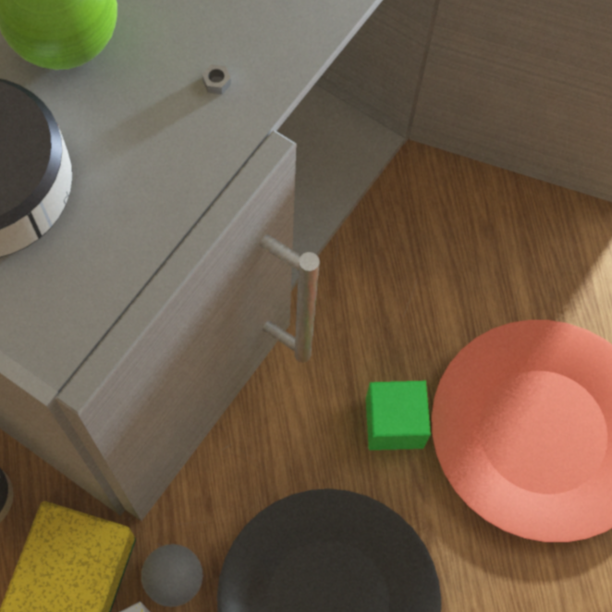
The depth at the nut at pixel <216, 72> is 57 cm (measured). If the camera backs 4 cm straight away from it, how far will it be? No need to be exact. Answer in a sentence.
It works out to 61 cm.
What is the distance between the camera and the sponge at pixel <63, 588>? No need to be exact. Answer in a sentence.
Along the camera's viewing axis, the sponge at pixel <63, 588> is 69 cm out.
